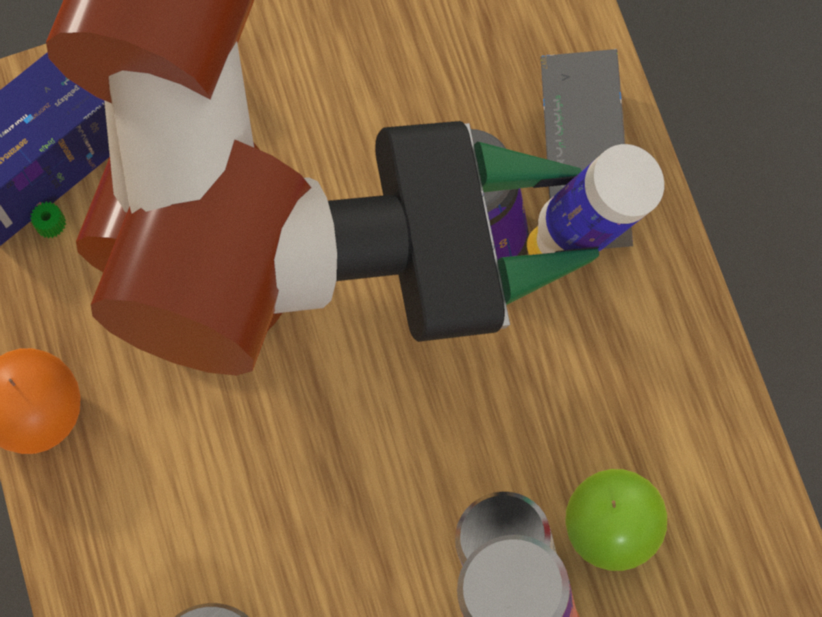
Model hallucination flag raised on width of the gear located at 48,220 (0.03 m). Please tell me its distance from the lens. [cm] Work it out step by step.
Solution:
True size ≈ 2.5 cm
Edge pixels: (35, 228), (61, 211)
Size in pixels = √((61 - 35)² + (228 - 211)²) = 31 px
Focal length ≈ 2380 px
Distance from the camera = focal length × true size / size in pixels = 2380 × 2.5 / 31 = 191.9 cm
